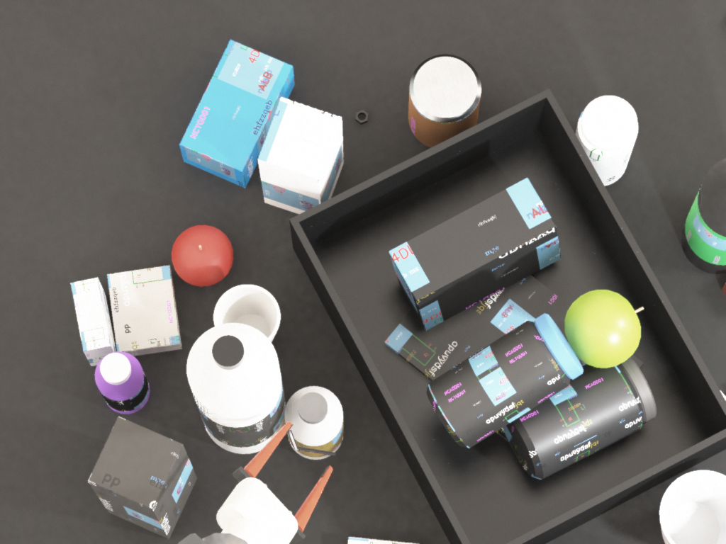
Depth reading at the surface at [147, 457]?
Looks like 8.3 feet.
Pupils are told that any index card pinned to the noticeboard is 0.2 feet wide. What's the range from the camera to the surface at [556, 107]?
The depth is 8.8 feet.
